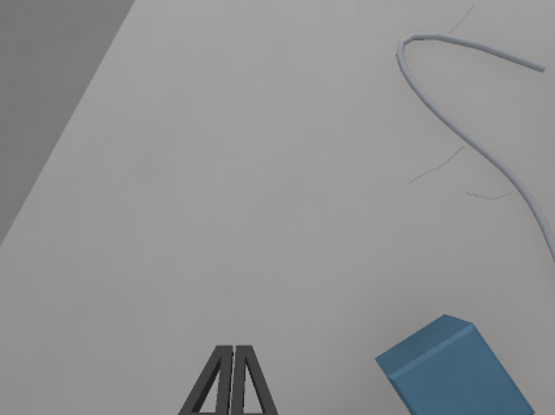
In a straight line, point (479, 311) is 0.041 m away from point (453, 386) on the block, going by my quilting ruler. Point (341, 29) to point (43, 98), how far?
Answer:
0.984 m
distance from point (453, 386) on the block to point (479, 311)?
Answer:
0.041 m
